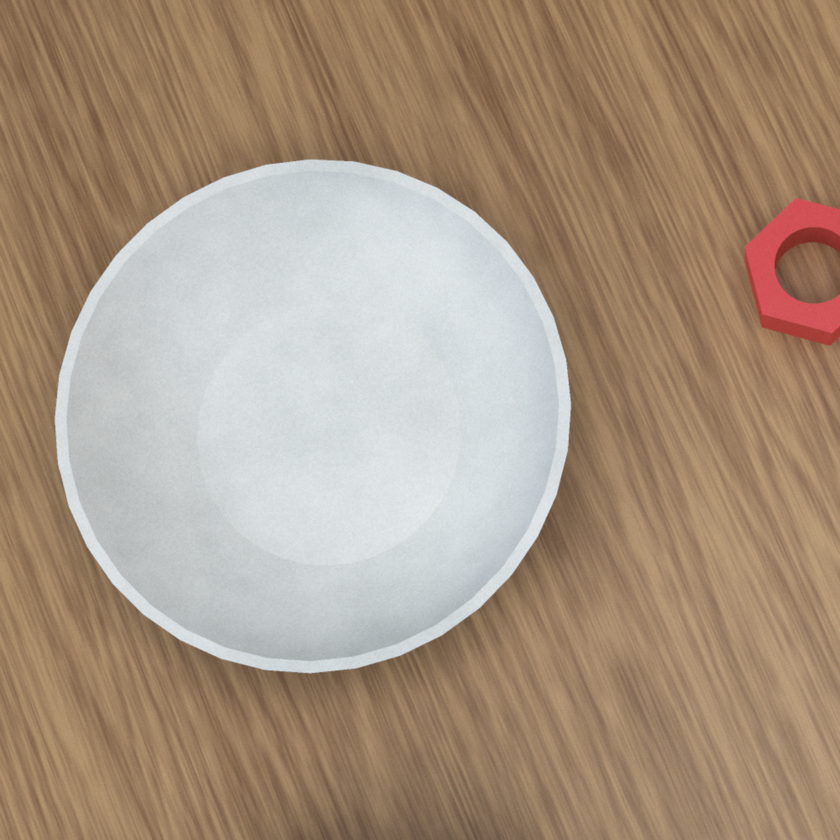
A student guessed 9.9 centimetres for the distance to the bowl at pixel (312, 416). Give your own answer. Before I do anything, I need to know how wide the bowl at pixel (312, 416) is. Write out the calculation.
Depth: about 70.1 cm
Opposite edges: (129, 599), (496, 232)
Span in the image = sqrt((496 - 129)^2 + (599 - 232)^2) = 519 px
Focal length: about 2760 px
True span = depth * span in the image / focal length = 70.1 * 519 / 2760 = 13.2 cm
